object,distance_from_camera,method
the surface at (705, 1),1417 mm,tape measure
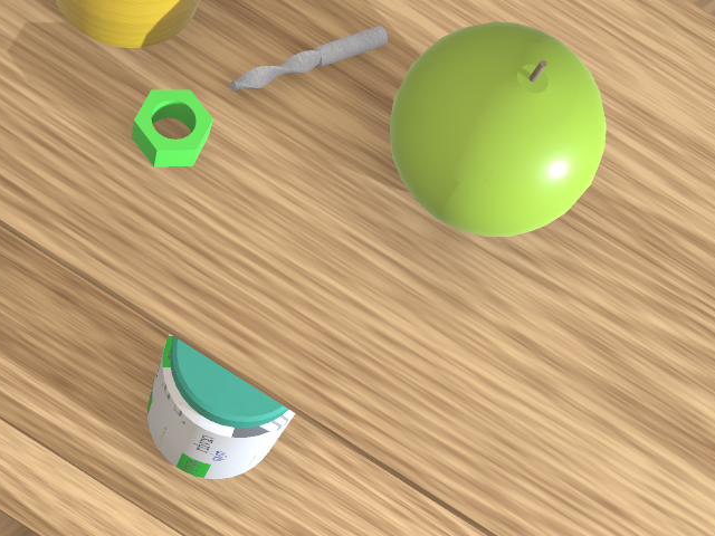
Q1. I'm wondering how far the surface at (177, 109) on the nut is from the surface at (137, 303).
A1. 85 mm

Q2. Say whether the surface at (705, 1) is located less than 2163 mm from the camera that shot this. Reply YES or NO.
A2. YES

